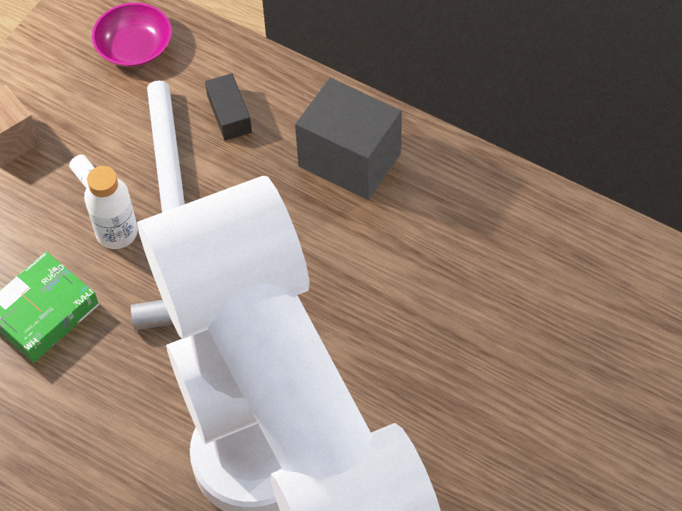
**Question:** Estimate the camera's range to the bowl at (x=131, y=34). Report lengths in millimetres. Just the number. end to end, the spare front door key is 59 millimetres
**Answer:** 1768

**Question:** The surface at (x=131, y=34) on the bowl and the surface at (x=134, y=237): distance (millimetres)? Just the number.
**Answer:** 277

